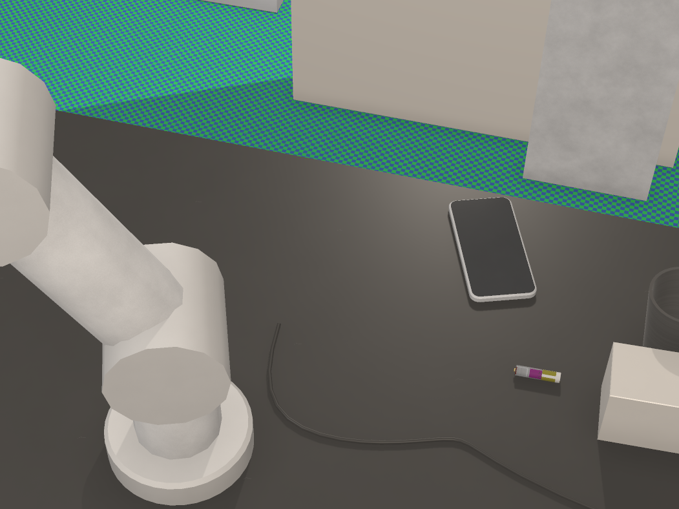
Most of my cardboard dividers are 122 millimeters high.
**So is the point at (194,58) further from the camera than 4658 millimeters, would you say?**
No

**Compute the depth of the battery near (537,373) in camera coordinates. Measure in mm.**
1229 millimeters

